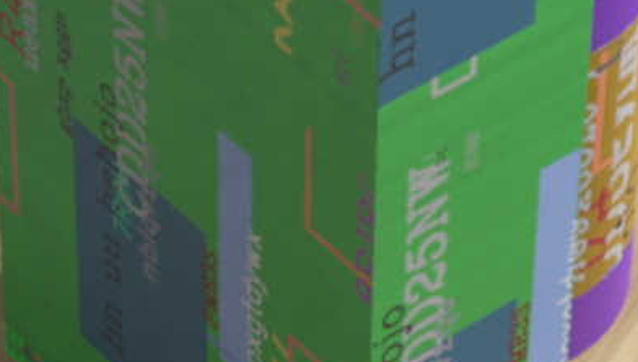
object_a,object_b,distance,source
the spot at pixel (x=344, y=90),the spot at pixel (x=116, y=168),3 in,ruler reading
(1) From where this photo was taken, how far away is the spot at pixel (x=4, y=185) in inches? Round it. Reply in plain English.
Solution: The range from the camera to the spot at pixel (x=4, y=185) is 27 in.
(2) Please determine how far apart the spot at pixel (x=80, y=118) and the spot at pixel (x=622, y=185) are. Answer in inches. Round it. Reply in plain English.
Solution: The segment joining the spot at pixel (x=80, y=118) and the spot at pixel (x=622, y=185) has a length of 4 in.
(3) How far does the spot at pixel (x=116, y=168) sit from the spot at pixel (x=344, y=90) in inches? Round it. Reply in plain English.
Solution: Between the spot at pixel (x=344, y=90) and the spot at pixel (x=116, y=168), the distance is 3 in.
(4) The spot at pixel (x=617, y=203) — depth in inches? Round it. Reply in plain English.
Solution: Measured from the camera, the spot at pixel (x=617, y=203) is 28 in away.
